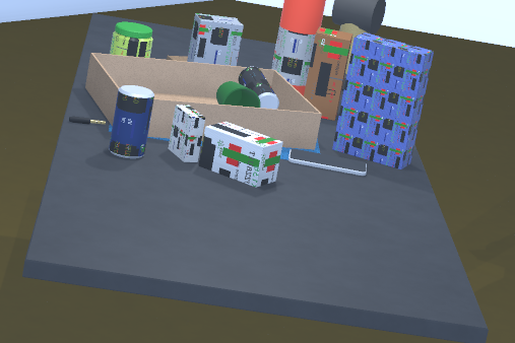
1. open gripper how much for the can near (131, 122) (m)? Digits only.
0.06
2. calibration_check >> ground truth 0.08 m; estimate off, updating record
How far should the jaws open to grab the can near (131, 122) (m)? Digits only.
0.08
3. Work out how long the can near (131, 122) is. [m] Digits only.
0.17
